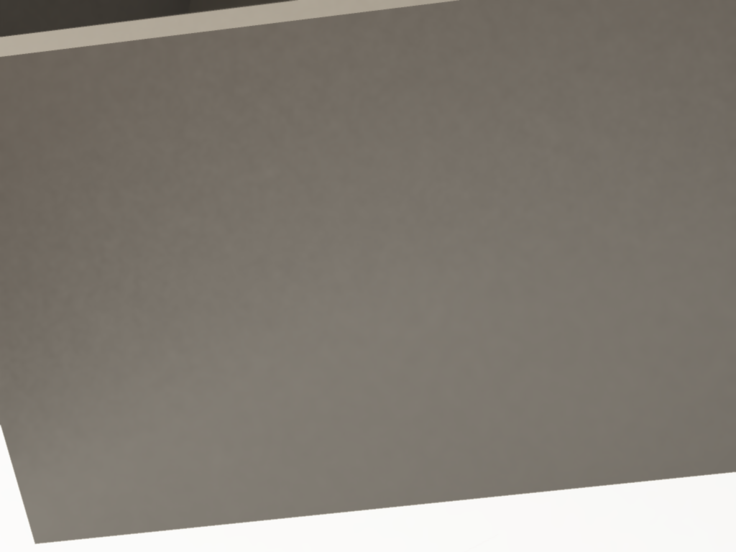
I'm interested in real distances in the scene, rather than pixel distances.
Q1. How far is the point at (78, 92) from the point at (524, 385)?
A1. Approximately 11.4 cm

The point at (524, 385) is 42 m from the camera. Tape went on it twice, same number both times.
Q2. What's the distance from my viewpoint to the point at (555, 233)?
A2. Approximately 39.9 cm

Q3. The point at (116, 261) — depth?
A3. Approximately 40.3 cm

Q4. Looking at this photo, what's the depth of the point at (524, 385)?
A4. About 41.9 cm, going by the photo. Is 42 m a typo?

